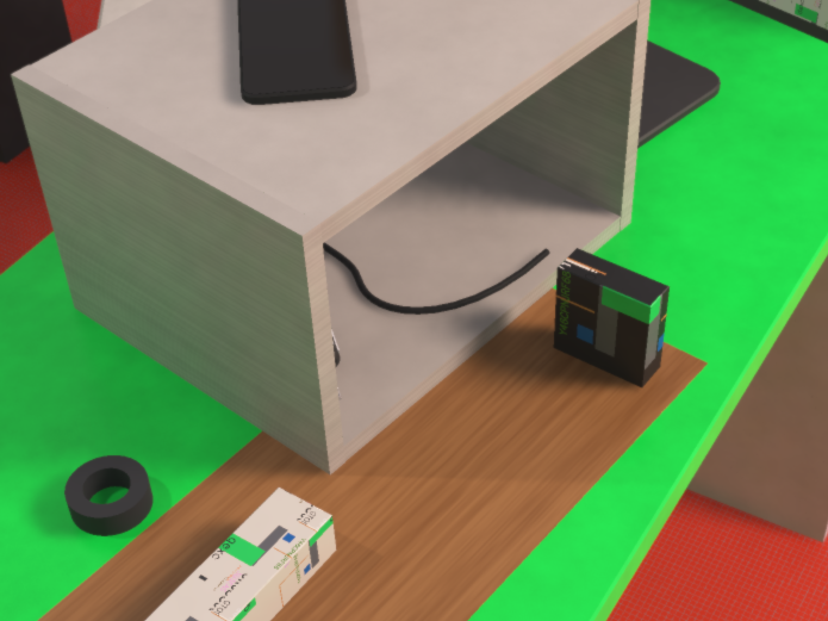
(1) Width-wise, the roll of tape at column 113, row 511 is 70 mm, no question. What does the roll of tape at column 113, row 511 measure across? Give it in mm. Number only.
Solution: 70
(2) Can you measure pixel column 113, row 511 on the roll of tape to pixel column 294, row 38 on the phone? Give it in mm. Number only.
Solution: 444
